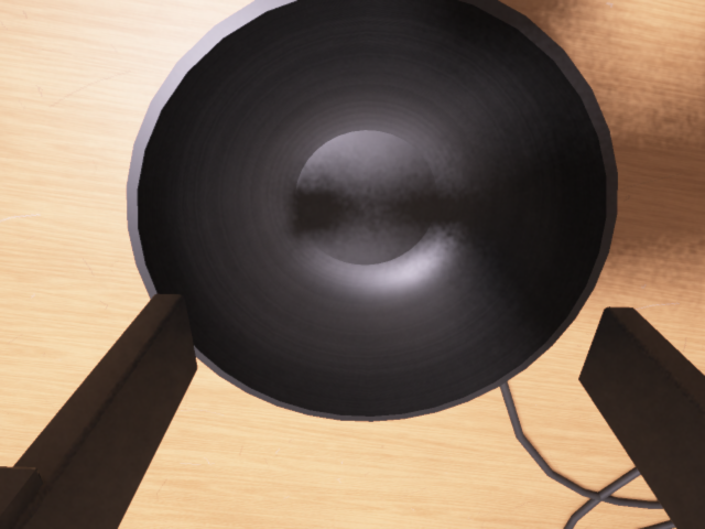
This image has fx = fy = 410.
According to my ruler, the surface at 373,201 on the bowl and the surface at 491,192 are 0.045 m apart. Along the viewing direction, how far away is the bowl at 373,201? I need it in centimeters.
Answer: 16.6
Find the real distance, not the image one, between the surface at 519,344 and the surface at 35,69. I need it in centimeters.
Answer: 19.8
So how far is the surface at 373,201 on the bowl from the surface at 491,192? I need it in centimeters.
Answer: 4.5
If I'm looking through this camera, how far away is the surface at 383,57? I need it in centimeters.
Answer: 12.8
